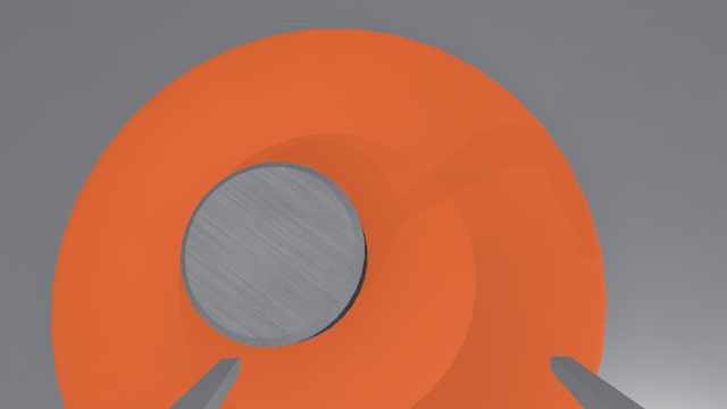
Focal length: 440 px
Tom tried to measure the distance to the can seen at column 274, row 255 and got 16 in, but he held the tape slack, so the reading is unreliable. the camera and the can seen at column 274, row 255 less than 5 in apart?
Nope
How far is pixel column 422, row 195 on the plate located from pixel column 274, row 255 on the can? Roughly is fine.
3 in
